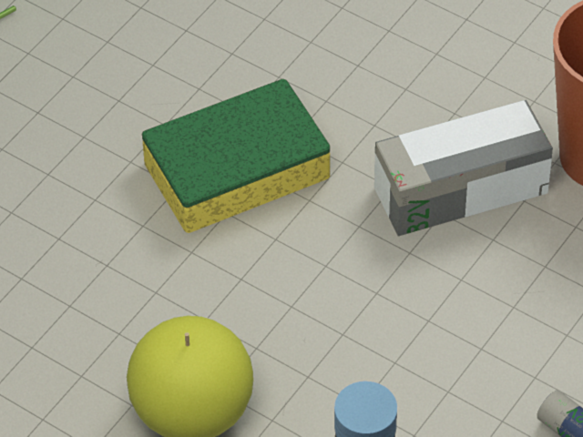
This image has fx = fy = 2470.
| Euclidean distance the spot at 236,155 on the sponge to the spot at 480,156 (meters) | 0.15 |
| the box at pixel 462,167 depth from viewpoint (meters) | 1.51 |
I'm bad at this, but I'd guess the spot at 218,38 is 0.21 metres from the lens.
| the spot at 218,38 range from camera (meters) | 1.64 |
